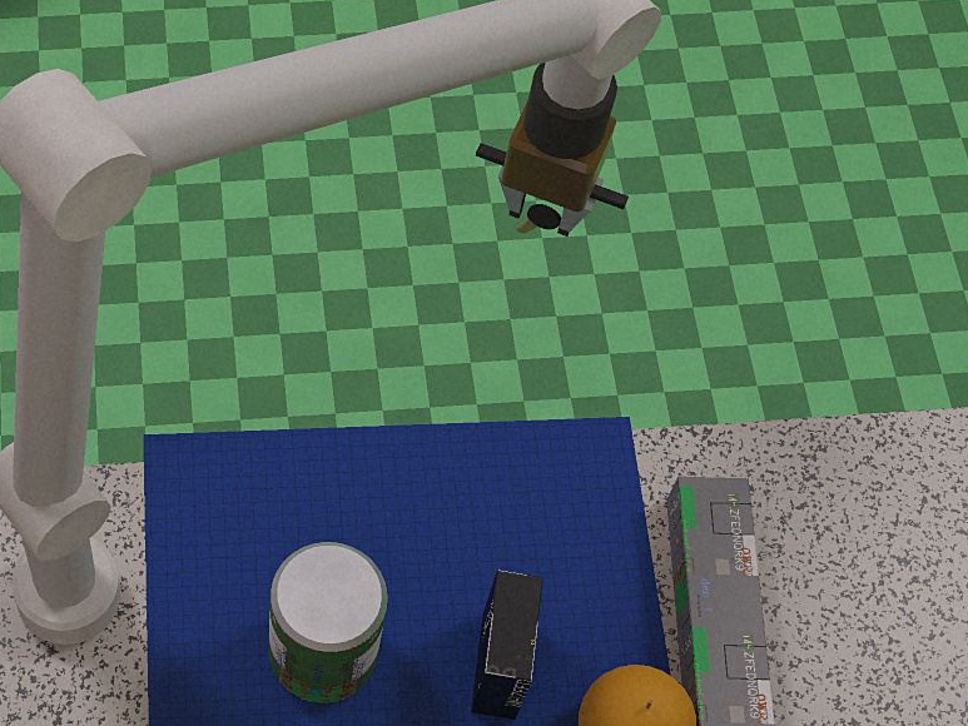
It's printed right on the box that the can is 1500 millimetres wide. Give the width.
It looks closer to 71 millimetres, so I'd double-check that 1500 millimetres.
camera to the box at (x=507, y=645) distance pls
1186 millimetres
